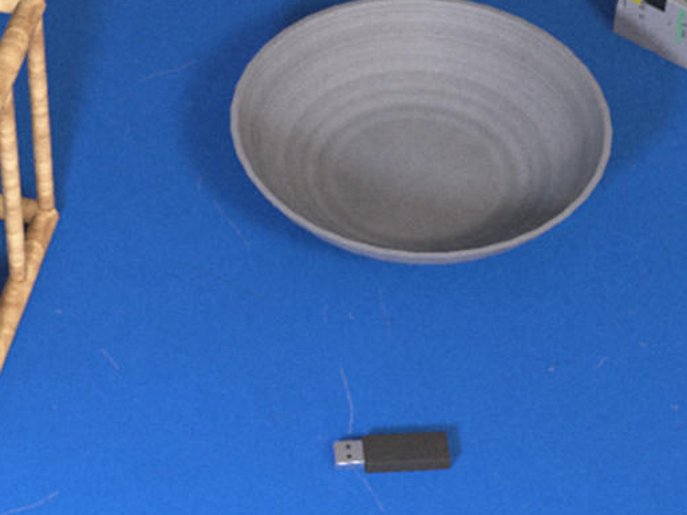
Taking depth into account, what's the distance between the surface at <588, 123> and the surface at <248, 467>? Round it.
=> They're about 24 cm apart.
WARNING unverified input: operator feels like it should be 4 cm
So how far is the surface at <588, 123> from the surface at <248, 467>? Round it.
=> I get 24 cm.
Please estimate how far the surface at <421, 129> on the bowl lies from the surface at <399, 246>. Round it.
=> Straight line: 8 cm.
